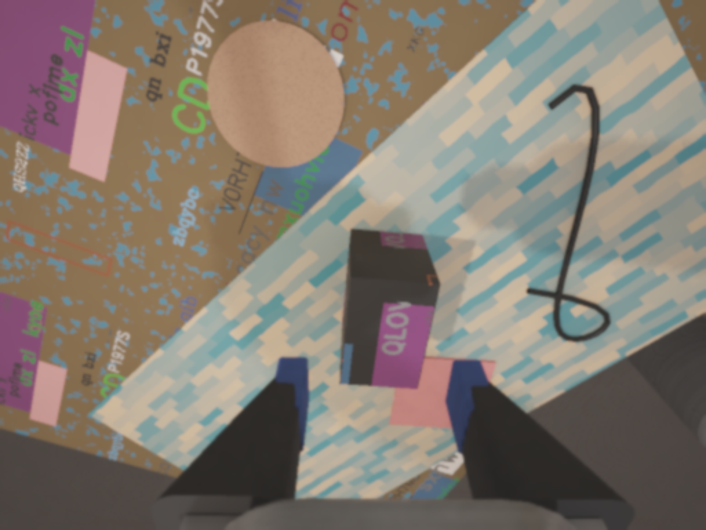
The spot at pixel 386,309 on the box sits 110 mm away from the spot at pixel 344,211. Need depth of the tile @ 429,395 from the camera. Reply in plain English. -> The tile @ 429,395 sits 486 mm from the camera.
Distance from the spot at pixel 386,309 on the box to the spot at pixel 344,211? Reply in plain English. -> As the crow flies, the spot at pixel 386,309 on the box to the spot at pixel 344,211 is 110 mm.
